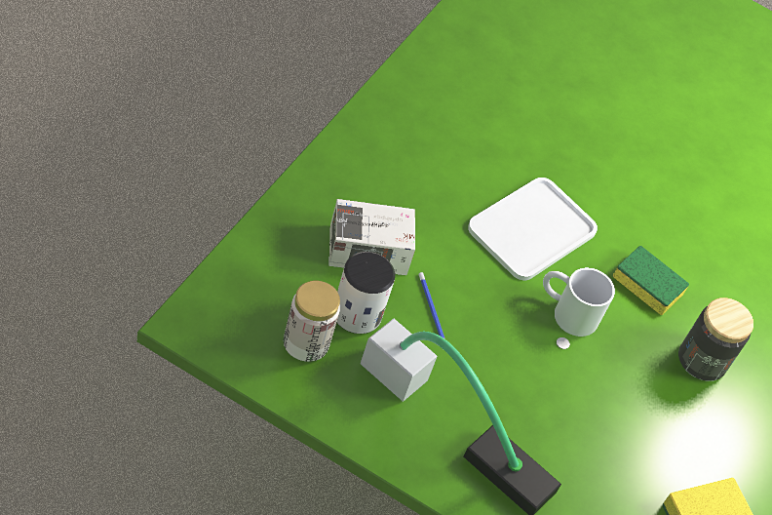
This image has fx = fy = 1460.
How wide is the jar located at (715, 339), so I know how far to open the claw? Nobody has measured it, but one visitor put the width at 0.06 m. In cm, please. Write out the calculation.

Depth ≈ 218.5 cm
Edges: (694, 324), (738, 354)
Size in the image = √((738 - 694)² + (354 - 324)²) = 53 px
Real size = depth × size in the image / focal length = 218.5 × 53 / 1460 = 7.9 cm
